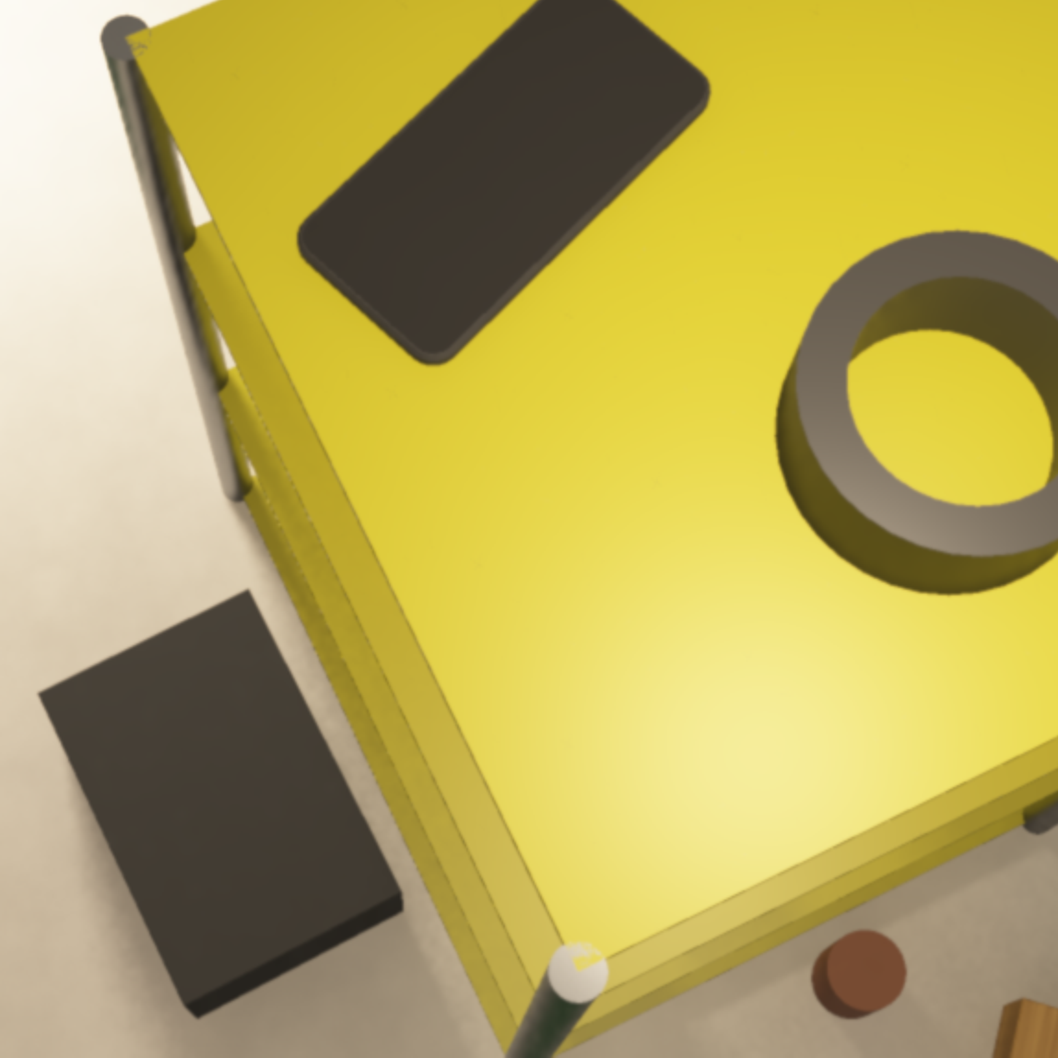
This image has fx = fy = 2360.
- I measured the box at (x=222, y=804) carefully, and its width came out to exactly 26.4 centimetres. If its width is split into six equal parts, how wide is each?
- 4.4 centimetres
